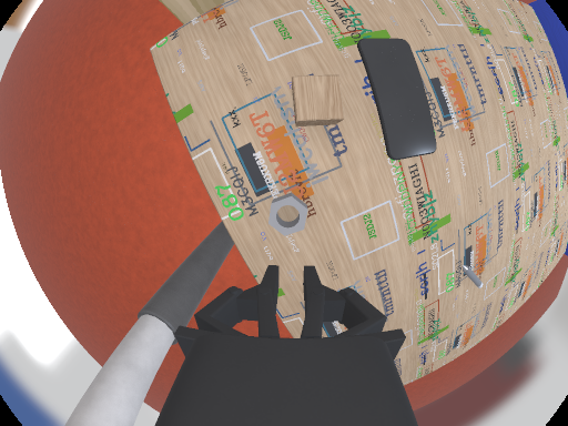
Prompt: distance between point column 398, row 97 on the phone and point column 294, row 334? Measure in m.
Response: About 0.36 m

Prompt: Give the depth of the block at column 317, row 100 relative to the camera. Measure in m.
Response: About 0.164 m

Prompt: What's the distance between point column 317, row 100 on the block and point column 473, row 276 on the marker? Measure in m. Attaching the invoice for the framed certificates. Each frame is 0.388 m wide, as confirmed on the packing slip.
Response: About 0.371 m

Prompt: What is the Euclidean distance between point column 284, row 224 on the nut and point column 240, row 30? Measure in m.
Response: About 0.24 m

